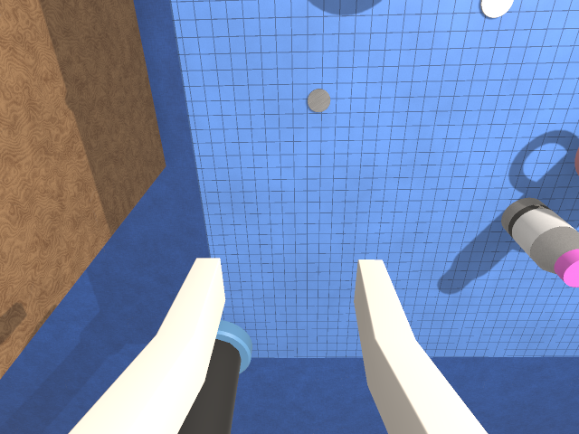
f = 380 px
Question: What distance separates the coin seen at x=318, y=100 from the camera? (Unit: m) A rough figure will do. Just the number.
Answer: 0.33

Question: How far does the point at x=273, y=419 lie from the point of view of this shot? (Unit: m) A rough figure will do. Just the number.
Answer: 1.76

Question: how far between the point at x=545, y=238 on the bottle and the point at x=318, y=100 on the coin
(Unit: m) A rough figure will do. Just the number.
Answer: 0.23

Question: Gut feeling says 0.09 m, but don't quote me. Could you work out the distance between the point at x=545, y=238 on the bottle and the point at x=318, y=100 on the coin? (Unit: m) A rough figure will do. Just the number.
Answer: 0.23

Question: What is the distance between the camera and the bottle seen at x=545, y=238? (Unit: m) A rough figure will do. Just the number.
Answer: 0.33

